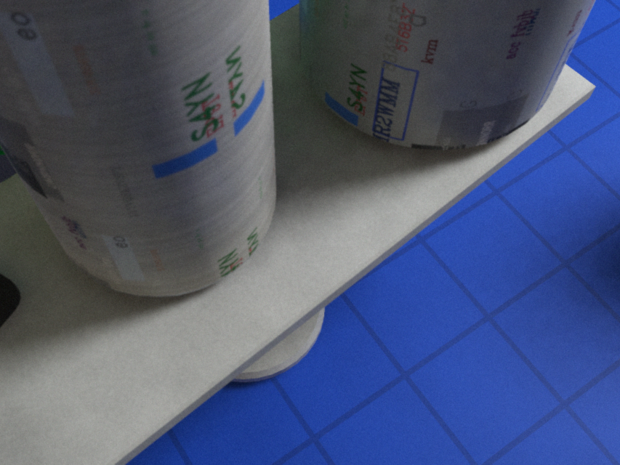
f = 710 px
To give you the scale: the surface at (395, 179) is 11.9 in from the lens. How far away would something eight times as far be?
95.2 in
